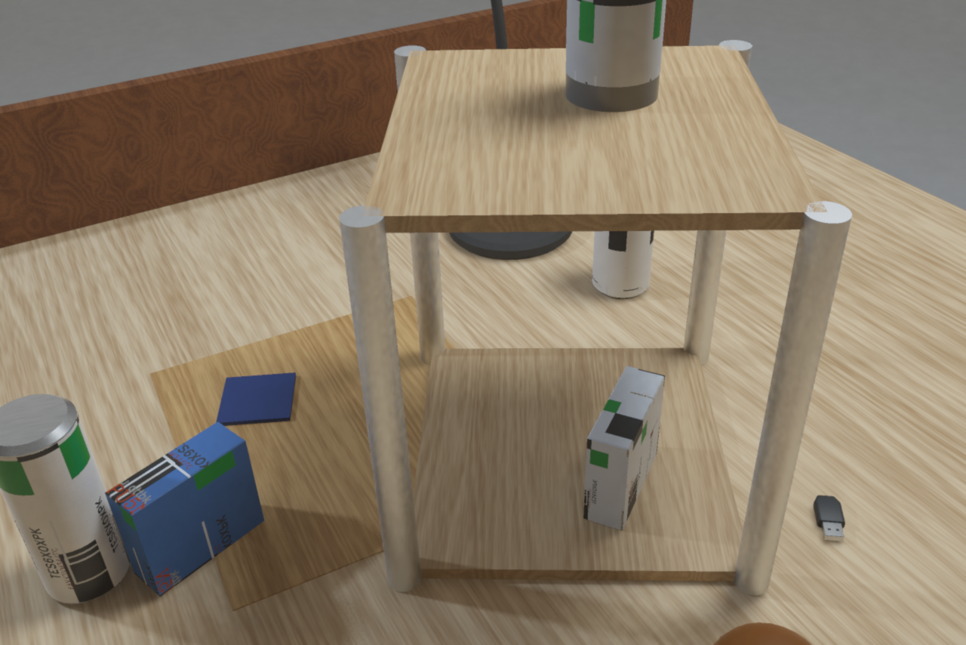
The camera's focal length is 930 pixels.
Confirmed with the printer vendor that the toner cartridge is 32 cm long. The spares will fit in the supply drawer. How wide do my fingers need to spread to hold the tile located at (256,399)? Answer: roughly 5.7 cm
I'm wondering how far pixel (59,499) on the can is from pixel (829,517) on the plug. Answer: 48.3 cm
